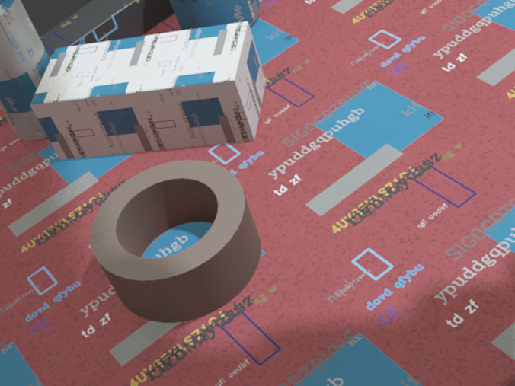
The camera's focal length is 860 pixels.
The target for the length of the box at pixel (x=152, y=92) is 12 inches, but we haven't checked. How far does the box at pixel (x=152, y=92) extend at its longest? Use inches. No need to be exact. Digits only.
8
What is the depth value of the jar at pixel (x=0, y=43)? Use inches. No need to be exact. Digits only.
28
